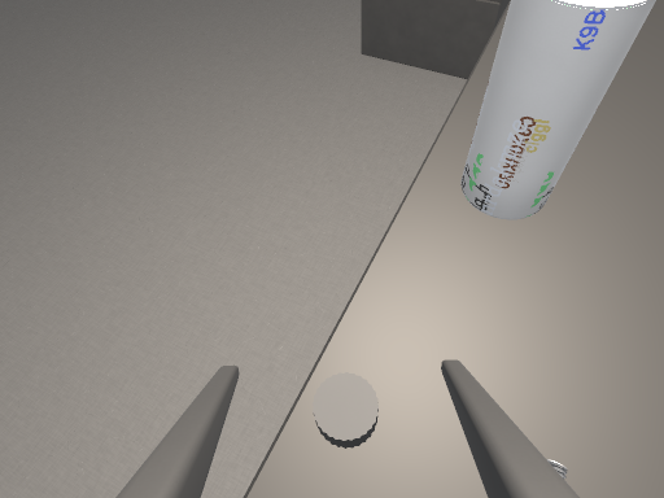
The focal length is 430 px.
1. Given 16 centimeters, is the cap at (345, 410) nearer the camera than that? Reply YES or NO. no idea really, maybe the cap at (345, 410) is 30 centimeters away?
NO
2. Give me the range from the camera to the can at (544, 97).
approximately 19.3 centimeters
